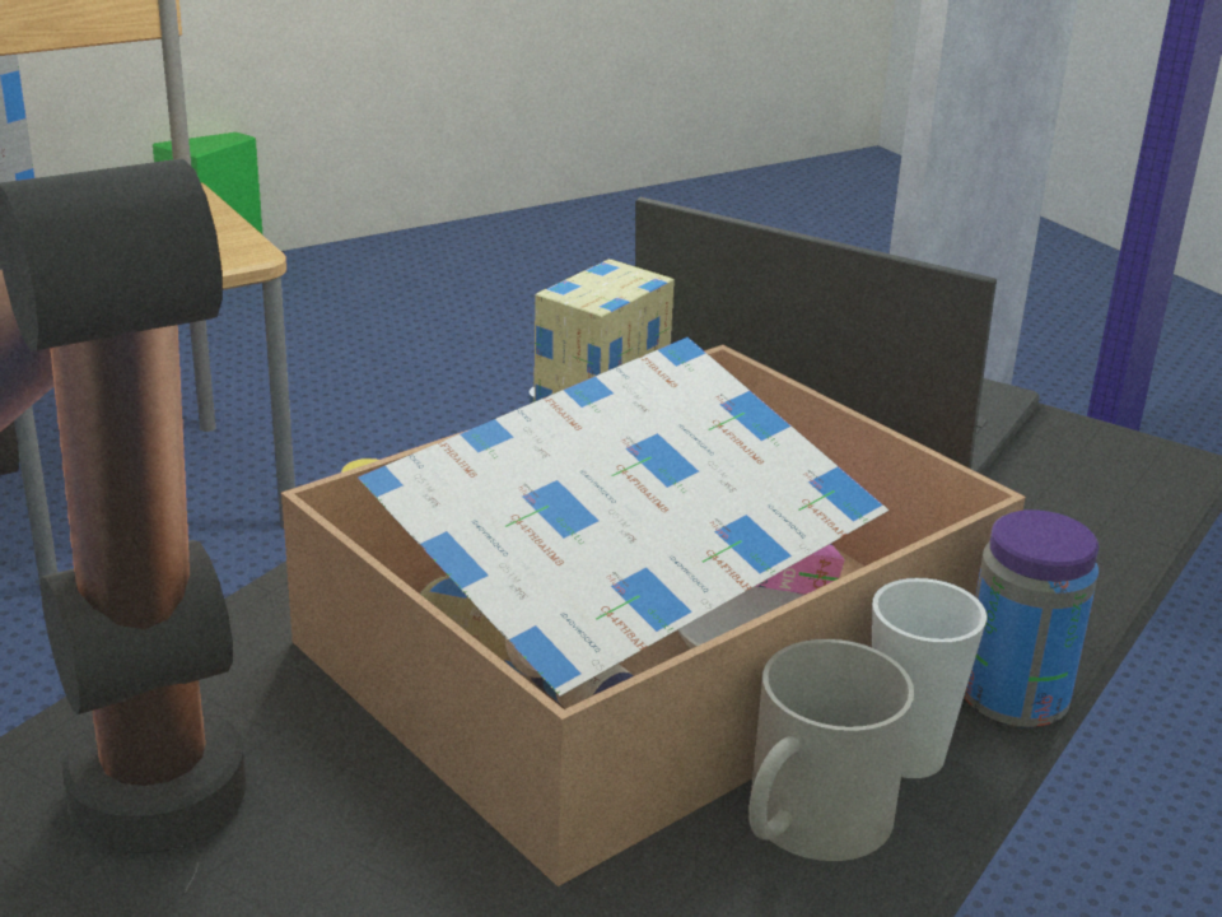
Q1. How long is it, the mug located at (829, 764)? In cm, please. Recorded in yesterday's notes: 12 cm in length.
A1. 12 cm

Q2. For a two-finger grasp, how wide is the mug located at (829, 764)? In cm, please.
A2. 7.8 cm

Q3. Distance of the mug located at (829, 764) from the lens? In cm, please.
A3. 83.9 cm

